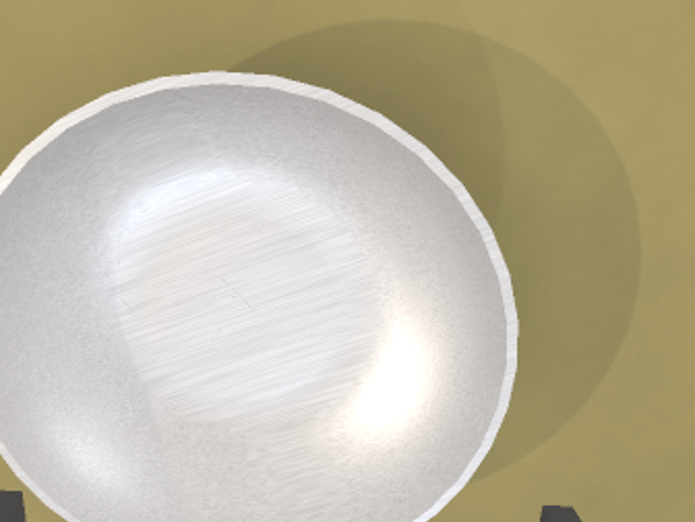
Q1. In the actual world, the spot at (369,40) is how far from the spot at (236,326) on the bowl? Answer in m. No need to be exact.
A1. Approximately 0.1 m

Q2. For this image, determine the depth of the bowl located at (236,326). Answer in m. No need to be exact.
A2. Approximately 0.27 m

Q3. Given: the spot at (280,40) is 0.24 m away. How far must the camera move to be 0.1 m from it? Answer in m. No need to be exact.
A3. 0.14 m

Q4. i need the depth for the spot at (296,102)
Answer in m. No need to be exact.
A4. Approximately 0.22 m

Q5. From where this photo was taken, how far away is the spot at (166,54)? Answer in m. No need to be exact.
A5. Approximately 0.24 m

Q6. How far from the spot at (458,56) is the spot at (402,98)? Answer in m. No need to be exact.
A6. Approximately 0.02 m

